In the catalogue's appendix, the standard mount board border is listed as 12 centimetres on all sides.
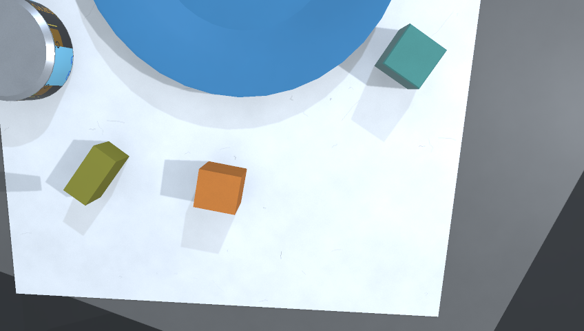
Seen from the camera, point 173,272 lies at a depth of 38 centimetres.
